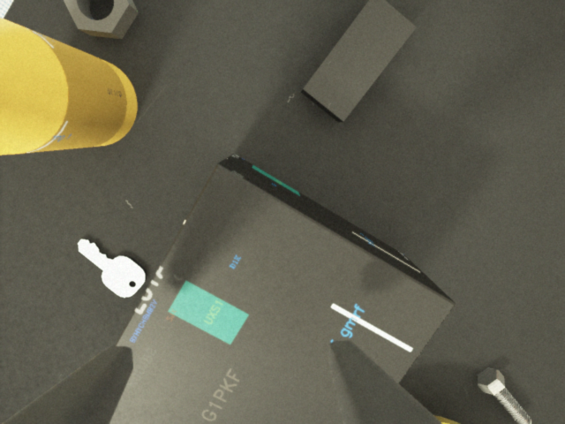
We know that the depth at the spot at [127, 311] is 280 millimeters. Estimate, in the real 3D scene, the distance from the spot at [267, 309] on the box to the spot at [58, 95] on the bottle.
I get 126 millimeters.
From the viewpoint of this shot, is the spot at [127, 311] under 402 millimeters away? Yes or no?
Yes.
